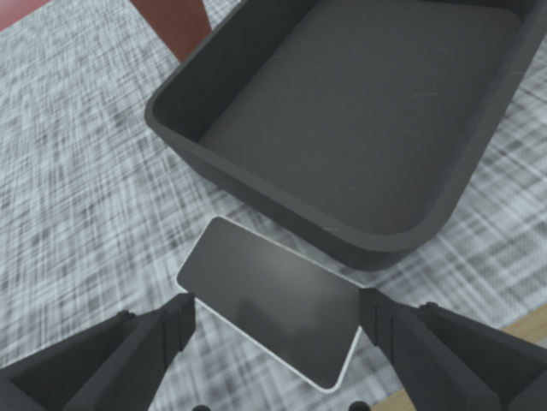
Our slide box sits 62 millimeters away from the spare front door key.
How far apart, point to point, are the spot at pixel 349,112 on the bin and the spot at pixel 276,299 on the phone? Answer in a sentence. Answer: From the spot at pixel 349,112 on the bin to the spot at pixel 276,299 on the phone it is 176 millimeters.
